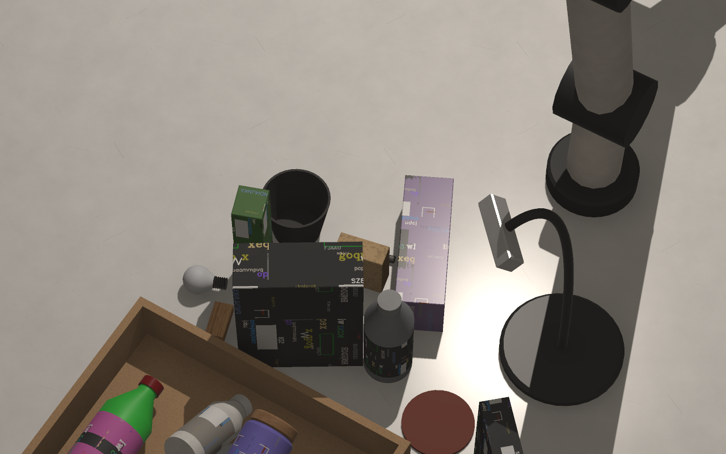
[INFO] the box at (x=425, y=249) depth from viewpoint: 2.85m.
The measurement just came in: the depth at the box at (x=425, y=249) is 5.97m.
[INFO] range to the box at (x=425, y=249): 5.97m.
